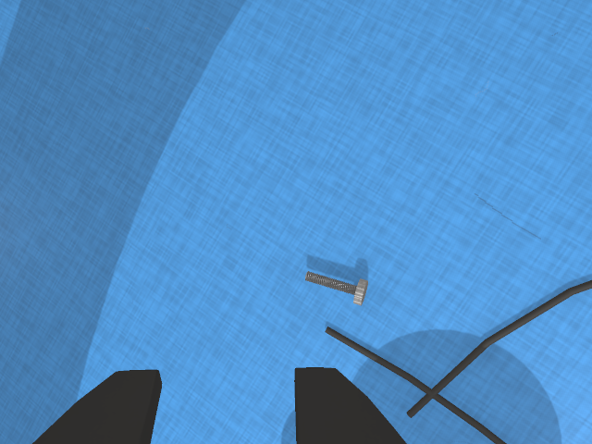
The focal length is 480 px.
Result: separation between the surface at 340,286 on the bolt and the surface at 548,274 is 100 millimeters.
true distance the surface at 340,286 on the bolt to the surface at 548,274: 100 millimeters
